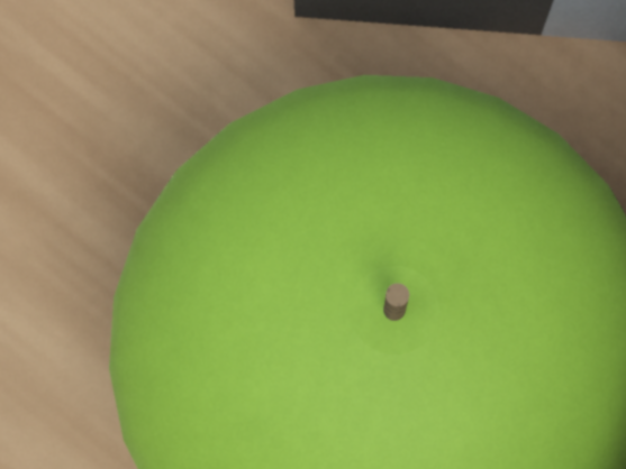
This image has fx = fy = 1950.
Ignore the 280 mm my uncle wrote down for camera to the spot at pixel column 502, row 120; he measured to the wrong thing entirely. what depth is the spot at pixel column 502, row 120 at 231 mm
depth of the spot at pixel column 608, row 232 228 mm
